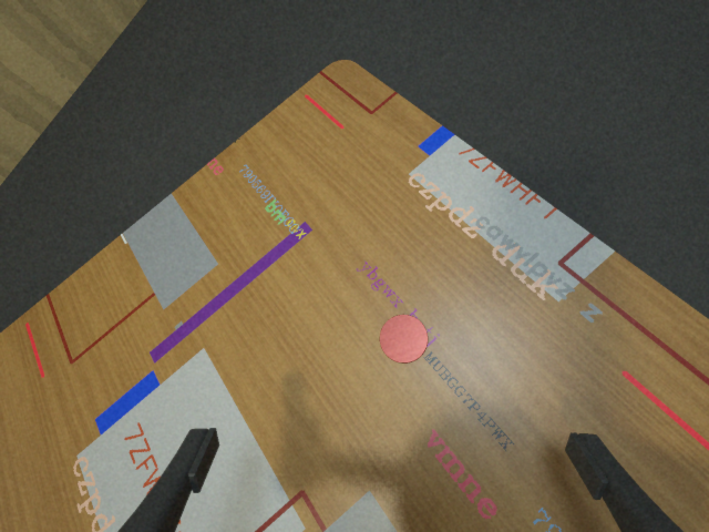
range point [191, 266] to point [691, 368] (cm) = 24.1
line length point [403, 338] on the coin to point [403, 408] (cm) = 3
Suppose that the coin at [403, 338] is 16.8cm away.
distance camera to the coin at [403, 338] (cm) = 16.8
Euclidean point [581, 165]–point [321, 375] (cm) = 16.3
